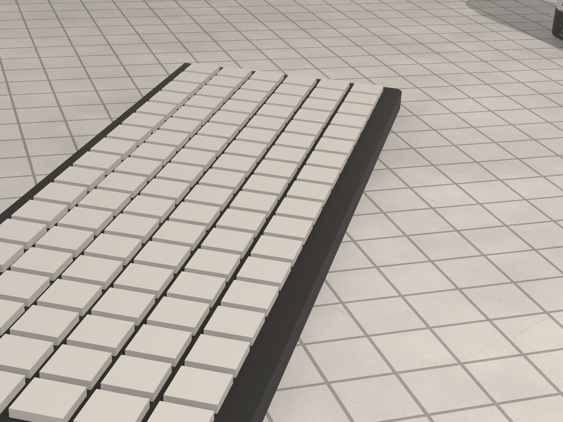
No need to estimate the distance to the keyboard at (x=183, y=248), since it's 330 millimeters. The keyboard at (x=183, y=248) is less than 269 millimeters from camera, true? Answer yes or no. no
